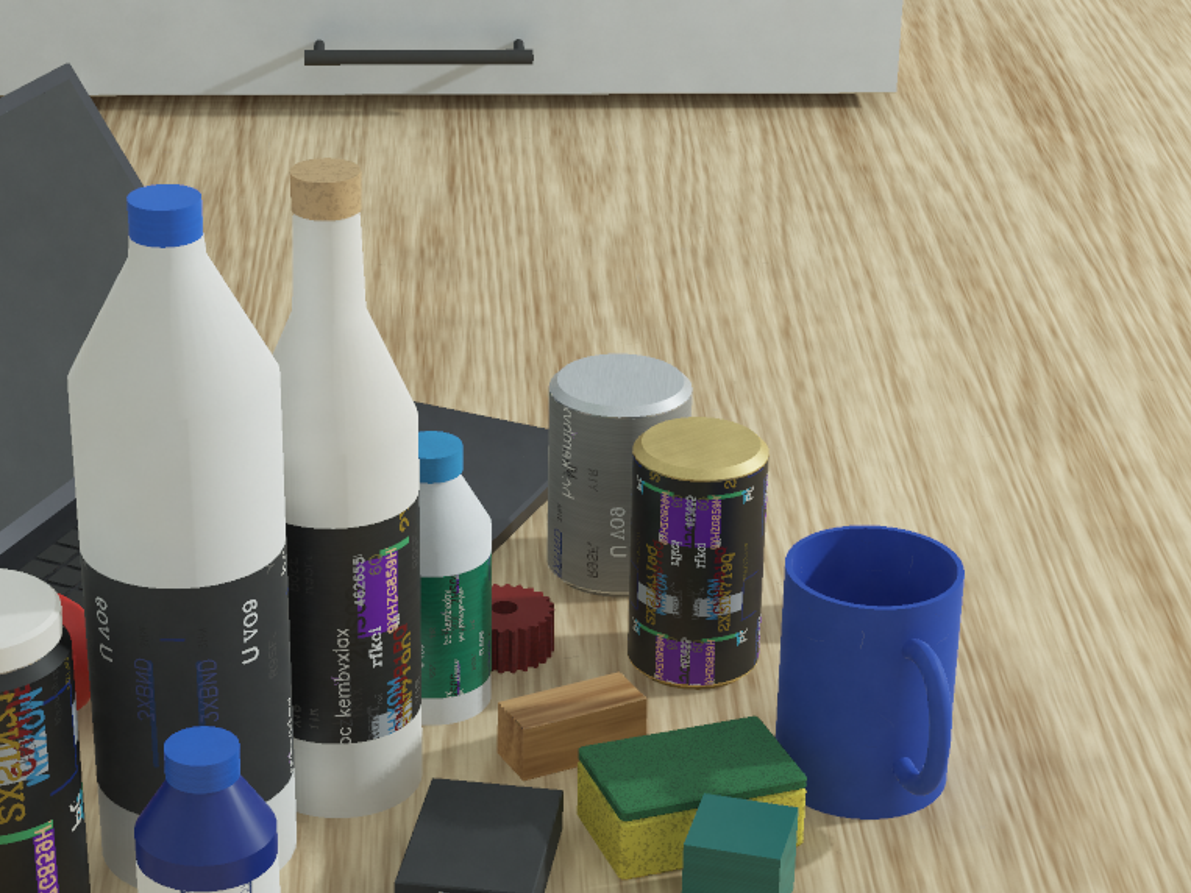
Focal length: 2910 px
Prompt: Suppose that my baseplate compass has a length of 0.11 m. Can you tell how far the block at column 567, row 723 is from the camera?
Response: approx. 1.36 m

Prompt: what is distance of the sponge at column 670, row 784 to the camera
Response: approx. 1.3 m

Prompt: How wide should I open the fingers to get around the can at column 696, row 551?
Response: approx. 0.06 m

